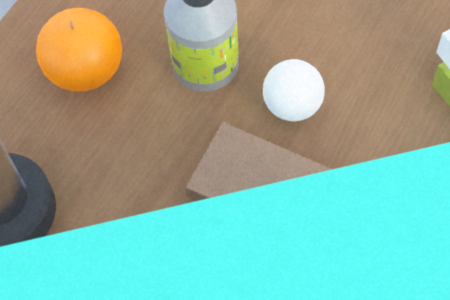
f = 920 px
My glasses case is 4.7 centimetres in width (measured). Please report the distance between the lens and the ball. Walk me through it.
Actual span ≈ 5.5 cm
Endpoints: (263, 90), (324, 90)
Span in the image = 324 - 263 = 61 px
Distance = focal length * actual span / span in the image = 920 * 5.5 / 61 = 83.0 cm
